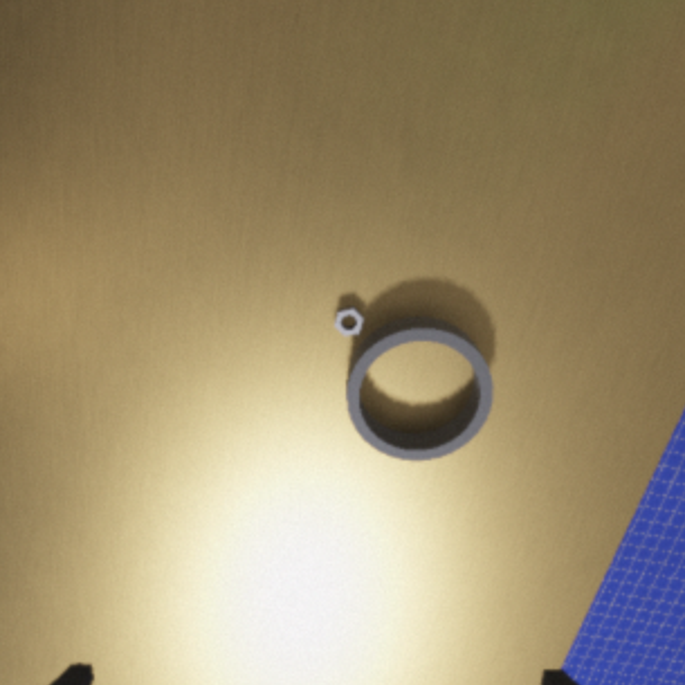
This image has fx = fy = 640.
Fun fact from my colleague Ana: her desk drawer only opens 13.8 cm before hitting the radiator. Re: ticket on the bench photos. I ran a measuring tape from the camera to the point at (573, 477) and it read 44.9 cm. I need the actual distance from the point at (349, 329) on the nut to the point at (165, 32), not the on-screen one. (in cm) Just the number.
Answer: 19.3
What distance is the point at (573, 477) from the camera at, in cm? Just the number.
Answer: 44.9
